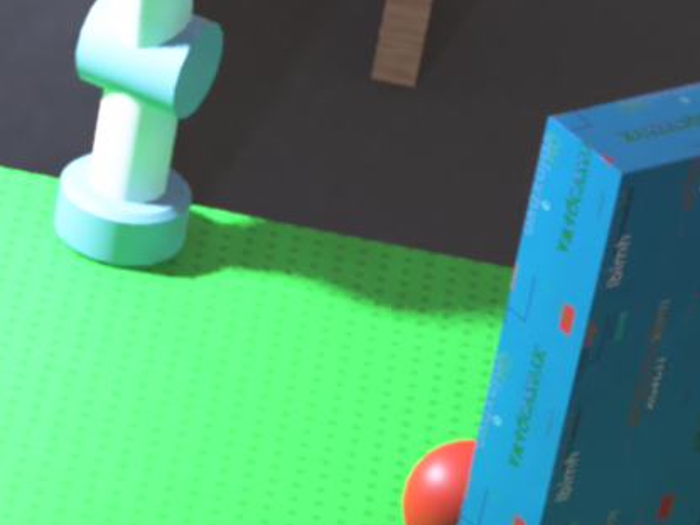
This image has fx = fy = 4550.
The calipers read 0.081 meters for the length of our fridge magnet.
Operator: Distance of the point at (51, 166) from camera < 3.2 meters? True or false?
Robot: False
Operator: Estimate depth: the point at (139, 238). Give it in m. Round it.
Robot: 2.5
